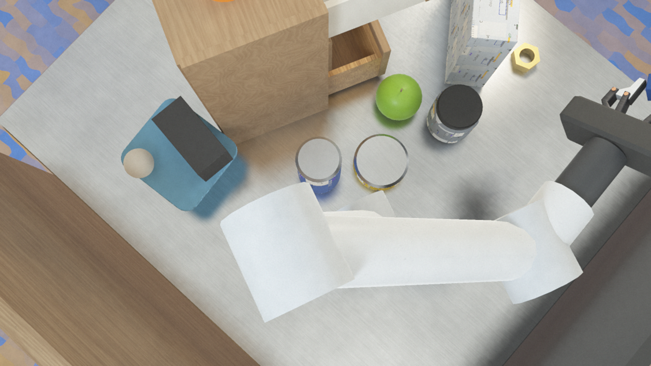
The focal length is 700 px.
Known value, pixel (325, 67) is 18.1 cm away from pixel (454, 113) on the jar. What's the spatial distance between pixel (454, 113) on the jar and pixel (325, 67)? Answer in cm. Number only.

18.1

